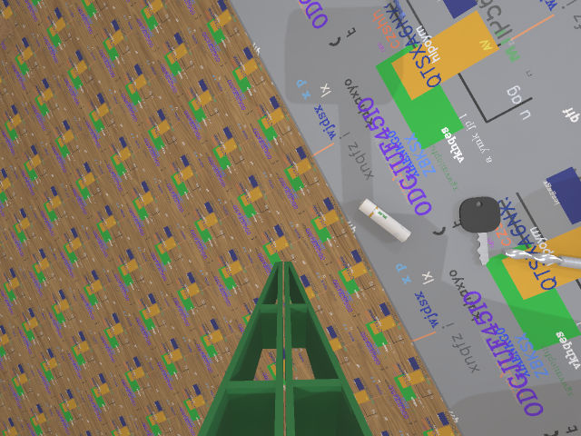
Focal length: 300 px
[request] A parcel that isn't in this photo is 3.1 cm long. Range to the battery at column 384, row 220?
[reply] 23.7 cm
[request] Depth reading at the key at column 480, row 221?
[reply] 22.9 cm
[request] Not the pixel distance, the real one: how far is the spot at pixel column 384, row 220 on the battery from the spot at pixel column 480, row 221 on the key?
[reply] 7.1 cm
